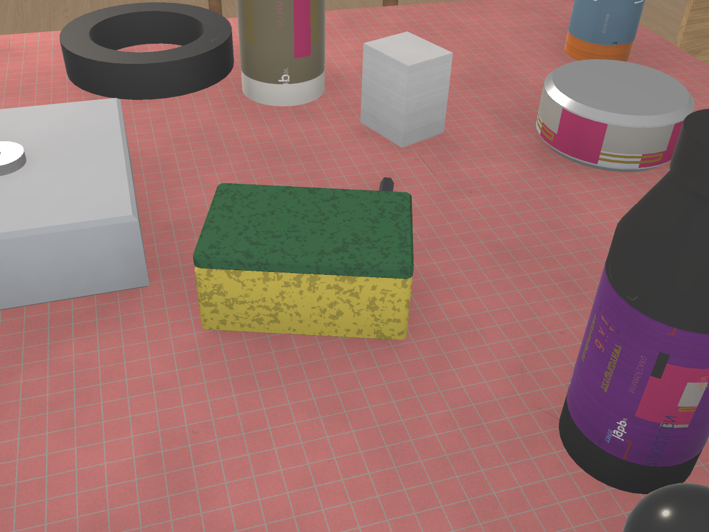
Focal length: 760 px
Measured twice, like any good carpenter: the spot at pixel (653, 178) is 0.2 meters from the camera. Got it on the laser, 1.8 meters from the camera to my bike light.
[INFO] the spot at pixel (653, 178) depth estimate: 0.2 meters
